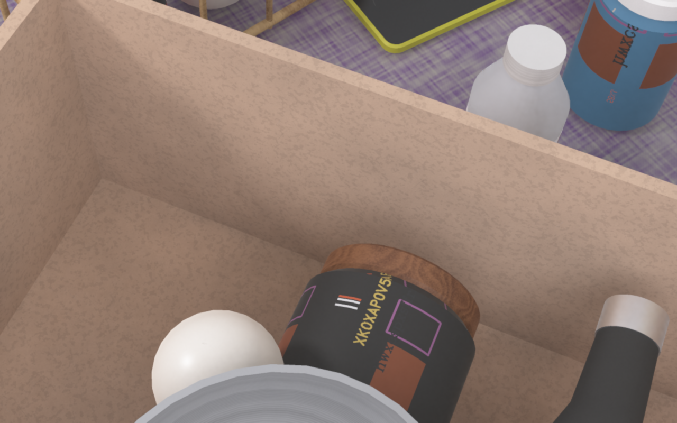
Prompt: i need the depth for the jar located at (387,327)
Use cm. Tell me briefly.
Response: It's 48 cm away.

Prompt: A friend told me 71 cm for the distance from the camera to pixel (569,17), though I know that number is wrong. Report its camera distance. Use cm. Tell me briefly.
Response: Its depth is about 74 cm.

